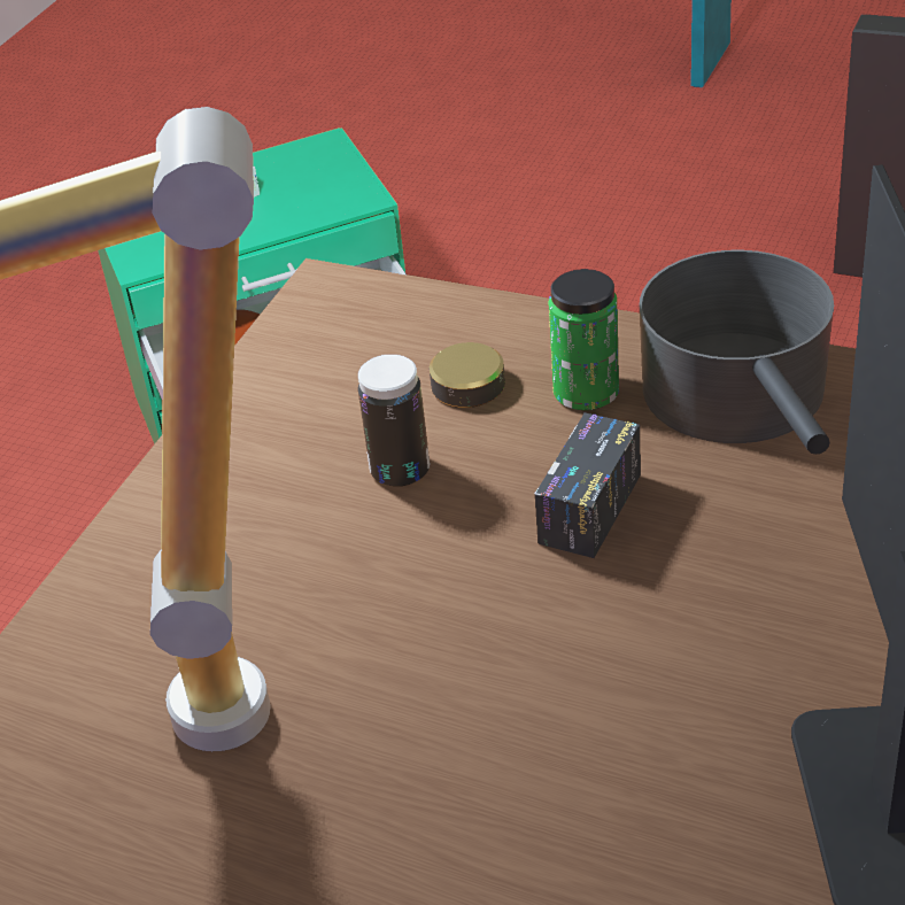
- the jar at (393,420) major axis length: 0.14 m
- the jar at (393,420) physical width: 0.07 m
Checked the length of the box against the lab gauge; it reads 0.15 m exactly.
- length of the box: 0.15 m
